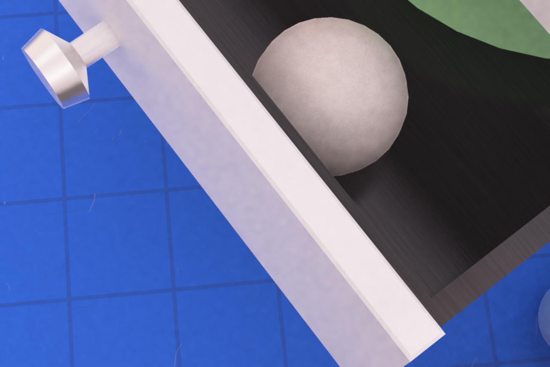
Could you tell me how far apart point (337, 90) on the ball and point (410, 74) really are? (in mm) 72
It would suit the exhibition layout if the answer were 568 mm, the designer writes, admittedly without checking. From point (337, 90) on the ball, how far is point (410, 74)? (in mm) 72
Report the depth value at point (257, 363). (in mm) 503
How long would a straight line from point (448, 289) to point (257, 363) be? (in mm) 225
